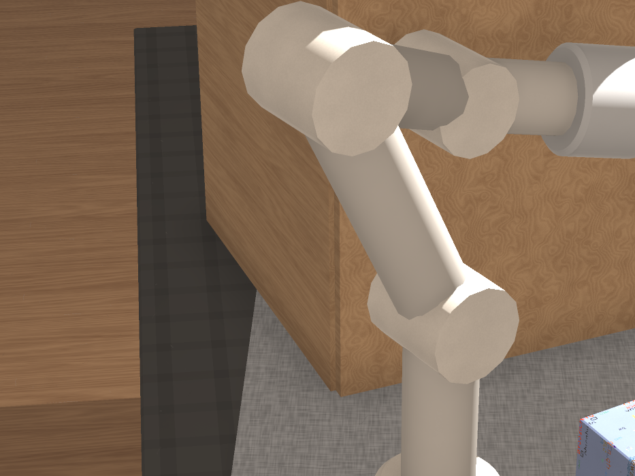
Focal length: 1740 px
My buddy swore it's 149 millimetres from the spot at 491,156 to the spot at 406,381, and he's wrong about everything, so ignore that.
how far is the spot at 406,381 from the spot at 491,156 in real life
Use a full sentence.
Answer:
The Euclidean distance from the spot at 491,156 to the spot at 406,381 measures 192 millimetres.
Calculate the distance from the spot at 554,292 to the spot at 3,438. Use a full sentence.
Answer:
A straight line from the spot at 554,292 to the spot at 3,438 would be 1367 millimetres long.
